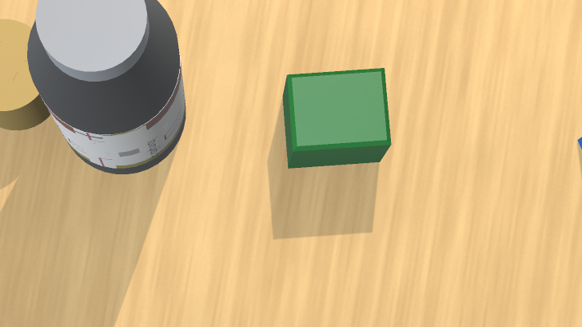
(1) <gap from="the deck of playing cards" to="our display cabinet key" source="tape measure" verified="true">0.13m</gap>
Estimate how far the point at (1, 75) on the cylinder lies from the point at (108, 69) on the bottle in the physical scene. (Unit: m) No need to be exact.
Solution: Approximately 0.11m.
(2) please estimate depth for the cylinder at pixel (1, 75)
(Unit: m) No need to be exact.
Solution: 0.52m.
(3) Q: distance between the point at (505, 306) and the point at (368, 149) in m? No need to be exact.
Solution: Straight line: 0.08m.
